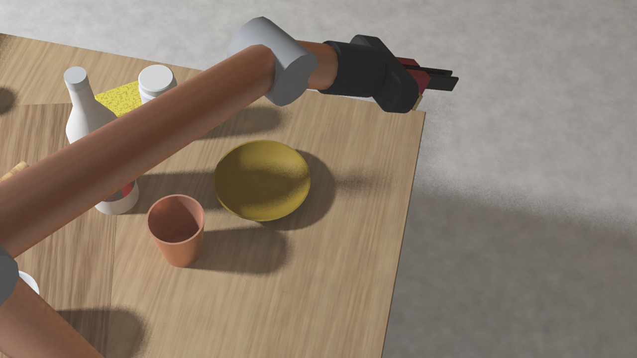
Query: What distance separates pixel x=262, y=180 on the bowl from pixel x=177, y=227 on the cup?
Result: 166 millimetres.
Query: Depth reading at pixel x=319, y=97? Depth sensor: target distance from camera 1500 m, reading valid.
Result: About 1455 millimetres, going by the photo. Is 1500 m a typo?
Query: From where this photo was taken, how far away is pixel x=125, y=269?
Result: 1256 millimetres.
